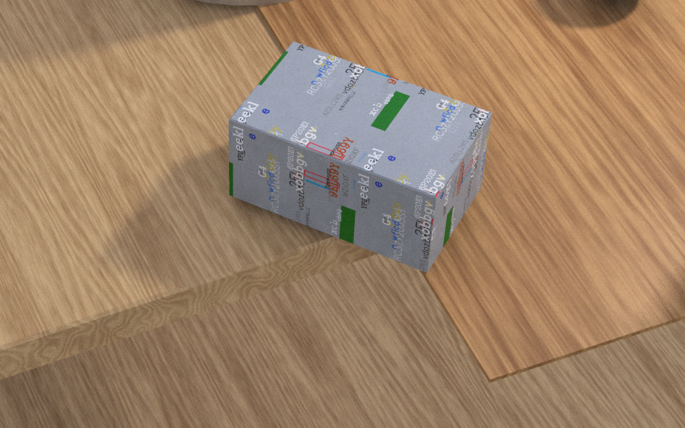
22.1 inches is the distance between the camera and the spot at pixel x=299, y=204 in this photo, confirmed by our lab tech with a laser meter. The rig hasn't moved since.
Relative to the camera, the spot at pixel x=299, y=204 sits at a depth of 22.1 inches.
